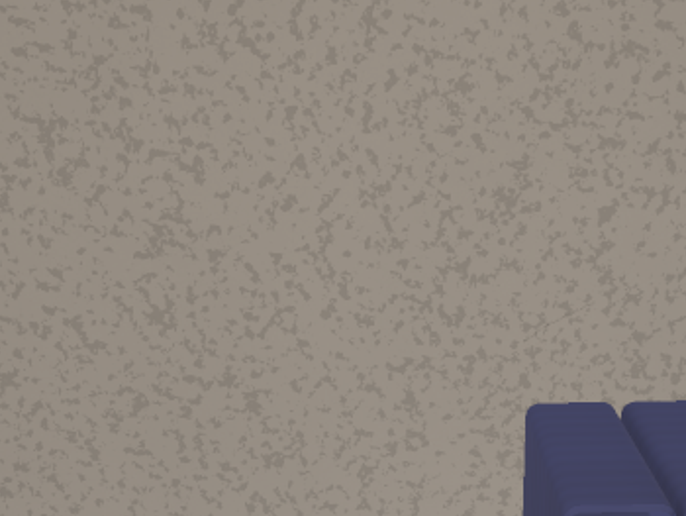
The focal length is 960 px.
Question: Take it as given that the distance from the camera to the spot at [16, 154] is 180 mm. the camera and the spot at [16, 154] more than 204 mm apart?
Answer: No.

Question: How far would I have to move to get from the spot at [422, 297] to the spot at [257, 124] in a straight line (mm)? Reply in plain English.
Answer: The straight-line distance between the spot at [422, 297] and the spot at [257, 124] is 44 mm.

